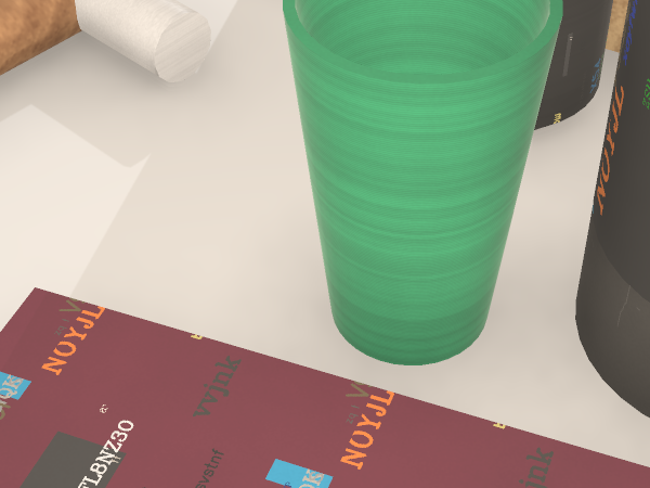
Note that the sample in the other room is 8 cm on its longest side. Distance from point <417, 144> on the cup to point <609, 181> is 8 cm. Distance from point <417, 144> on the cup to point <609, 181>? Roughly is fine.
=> It's 8 cm, as stated.
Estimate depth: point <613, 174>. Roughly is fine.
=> 42 cm.
